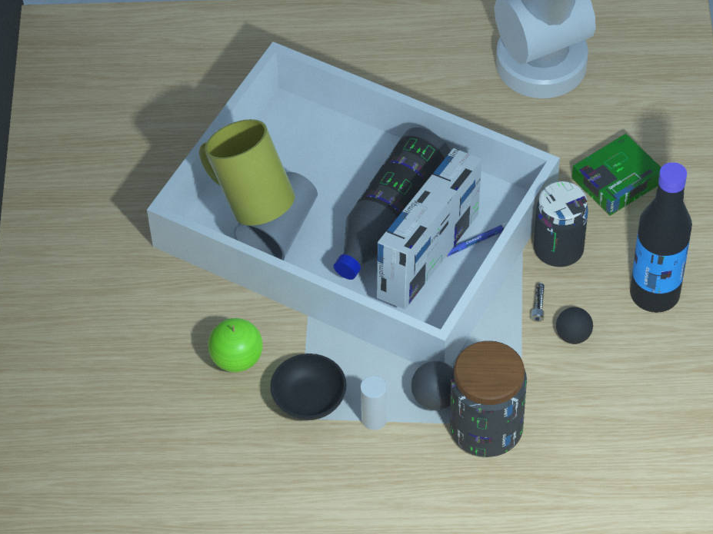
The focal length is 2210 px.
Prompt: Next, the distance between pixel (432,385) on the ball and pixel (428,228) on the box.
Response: About 0.19 m.

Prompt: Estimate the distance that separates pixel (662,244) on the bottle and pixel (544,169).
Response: About 0.21 m.

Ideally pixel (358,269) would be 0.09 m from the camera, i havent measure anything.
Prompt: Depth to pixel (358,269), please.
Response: About 2.61 m.

